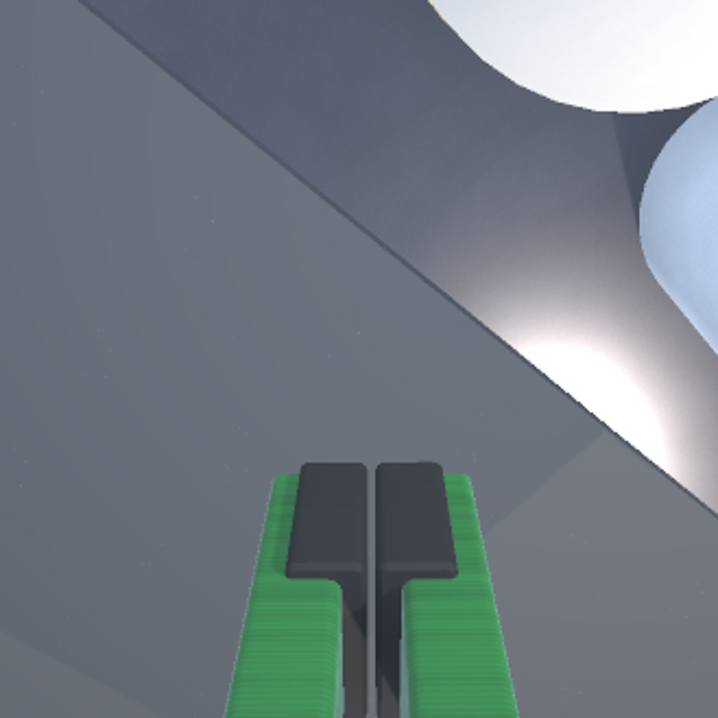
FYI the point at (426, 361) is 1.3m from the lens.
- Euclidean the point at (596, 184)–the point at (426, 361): 1.05m
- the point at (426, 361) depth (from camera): 1.3m
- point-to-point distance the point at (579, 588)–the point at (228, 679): 0.73m
